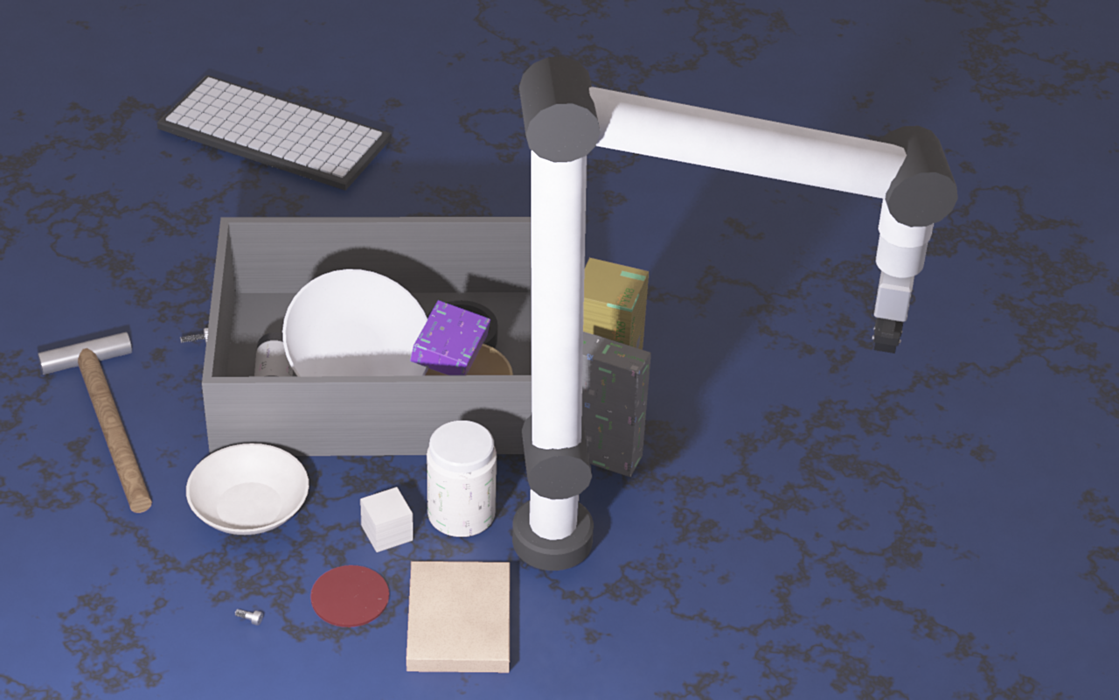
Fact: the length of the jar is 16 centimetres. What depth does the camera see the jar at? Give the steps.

True size = 16.0 cm, as given
Opposite edges: (462, 421), (462, 535)
Size in pixels = 535 - 421 = 114 px
Focal length ≈ 2130 px
Distance from the camera = focal length · true size / size in pixels = 2130 · 16.0 / 114 = 298.9 cm
